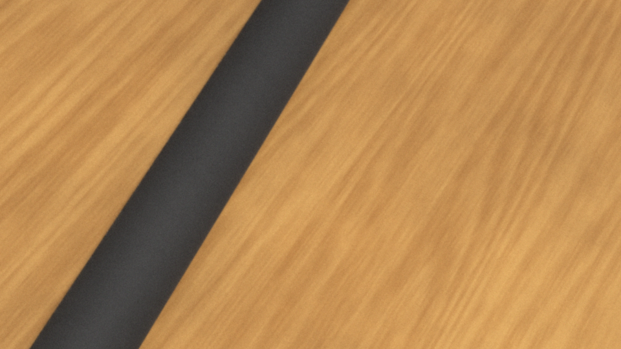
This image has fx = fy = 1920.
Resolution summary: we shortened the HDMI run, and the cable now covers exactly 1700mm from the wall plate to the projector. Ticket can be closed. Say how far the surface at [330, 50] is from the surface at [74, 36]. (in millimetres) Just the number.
90
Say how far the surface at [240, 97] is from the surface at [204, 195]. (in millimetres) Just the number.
42
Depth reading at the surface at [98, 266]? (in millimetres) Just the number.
522
